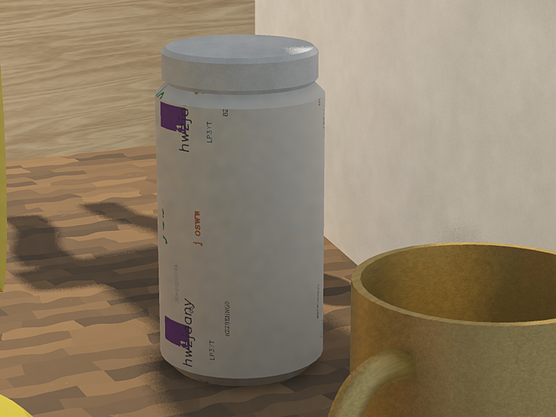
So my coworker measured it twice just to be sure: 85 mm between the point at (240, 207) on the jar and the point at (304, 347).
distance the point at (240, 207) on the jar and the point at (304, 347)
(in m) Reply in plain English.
The straight-line distance between the point at (240, 207) on the jar and the point at (304, 347) is 0.085 metres.
